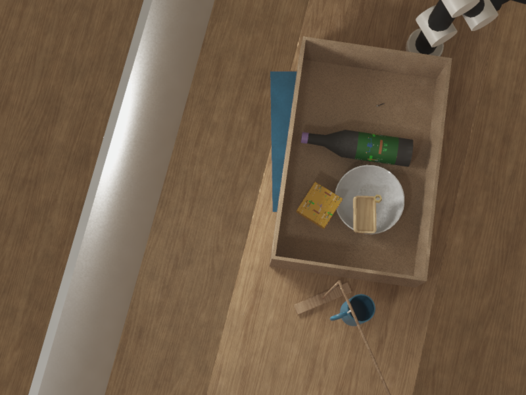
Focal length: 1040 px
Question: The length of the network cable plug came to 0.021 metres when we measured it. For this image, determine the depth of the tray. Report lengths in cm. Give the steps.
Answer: Actual size ≈ 9.7 cm
Endpoints: (364, 196), (364, 232)
Size in the image = 232 - 196 = 36 px
Depth = focal length · actual size / size in the image = 1040 · 9.7 / 36 = 280.2 cm
